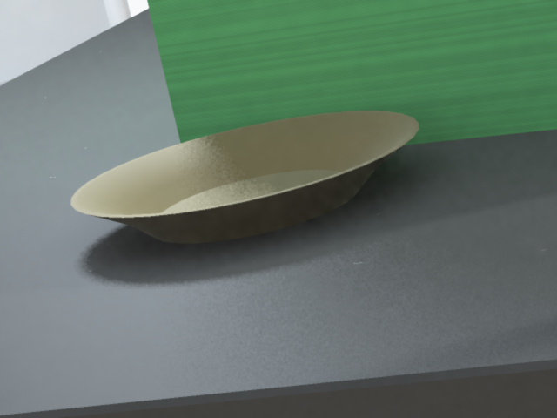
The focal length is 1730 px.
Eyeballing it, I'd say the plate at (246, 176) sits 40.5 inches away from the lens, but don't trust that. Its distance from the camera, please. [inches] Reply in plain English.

The distance between the lens and the plate at (246, 176) is 30.1 inches.

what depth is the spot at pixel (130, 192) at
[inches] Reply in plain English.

In camera coordinates, the spot at pixel (130, 192) has a depth of 29.4 inches.

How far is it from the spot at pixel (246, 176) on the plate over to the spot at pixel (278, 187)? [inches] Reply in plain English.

The vector from the spot at pixel (246, 176) on the plate to the spot at pixel (278, 187) has a length of 1.3 inches.

